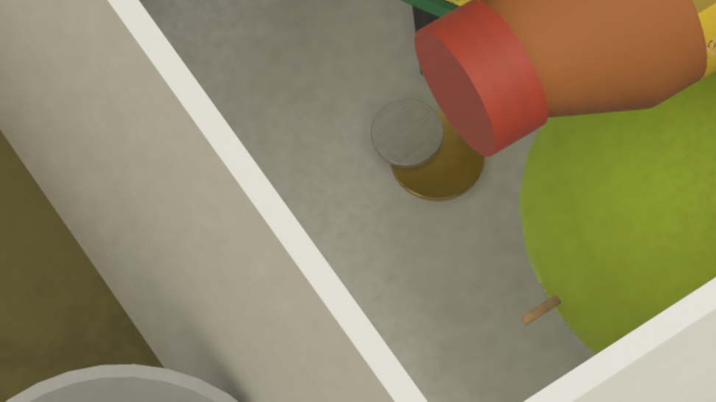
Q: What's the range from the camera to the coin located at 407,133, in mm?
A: approx. 907 millimetres
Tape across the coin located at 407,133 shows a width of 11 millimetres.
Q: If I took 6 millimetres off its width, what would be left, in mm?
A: 5 millimetres
